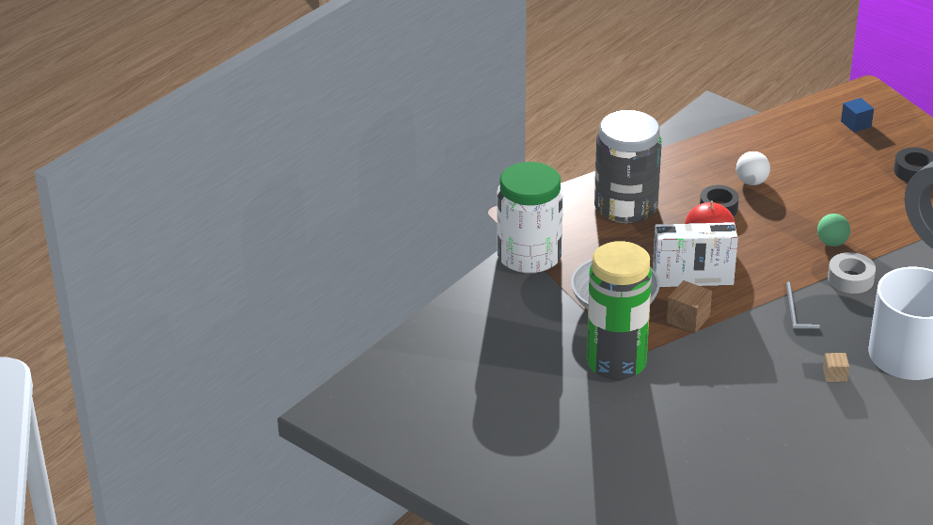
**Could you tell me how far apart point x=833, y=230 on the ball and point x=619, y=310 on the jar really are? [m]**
approx. 0.37 meters

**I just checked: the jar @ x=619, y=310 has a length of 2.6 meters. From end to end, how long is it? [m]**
I think there's been a mix-up: it looks like 0.16 meters, not 2.6 meters.

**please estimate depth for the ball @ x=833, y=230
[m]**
approx. 2.33 meters

